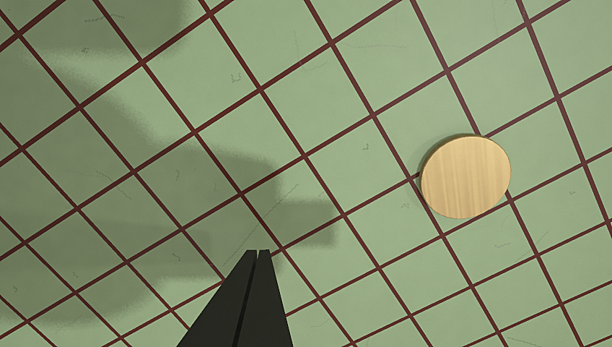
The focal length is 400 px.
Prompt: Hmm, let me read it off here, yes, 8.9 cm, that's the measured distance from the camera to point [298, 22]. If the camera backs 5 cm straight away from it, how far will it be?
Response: 13.9 cm

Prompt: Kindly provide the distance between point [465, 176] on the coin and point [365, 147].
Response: ~2.6 cm

